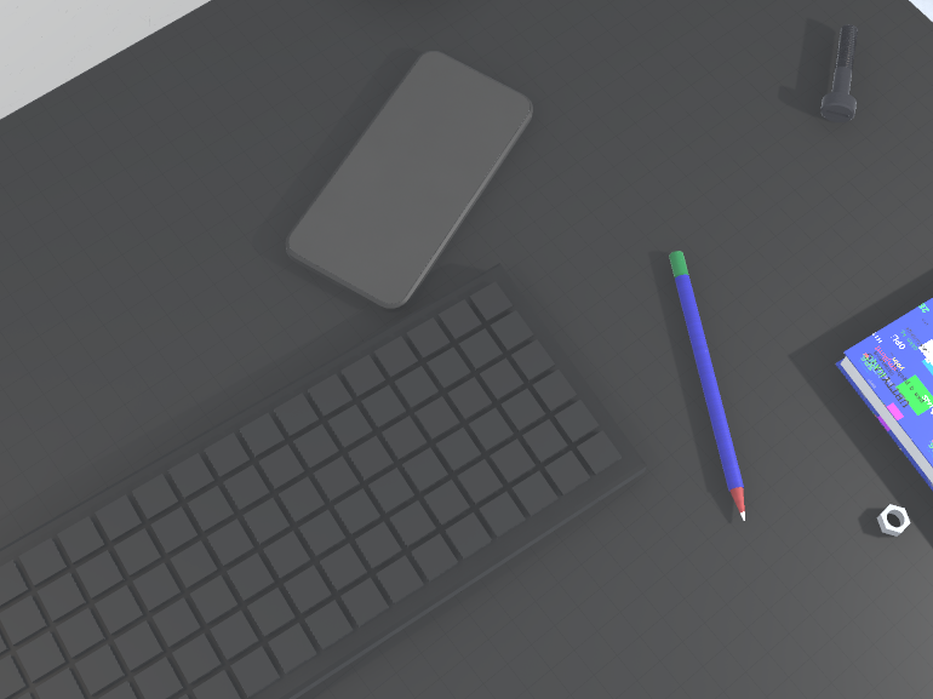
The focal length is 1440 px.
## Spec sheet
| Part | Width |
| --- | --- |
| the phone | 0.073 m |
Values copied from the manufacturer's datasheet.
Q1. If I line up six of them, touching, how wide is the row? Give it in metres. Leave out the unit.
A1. 0.438

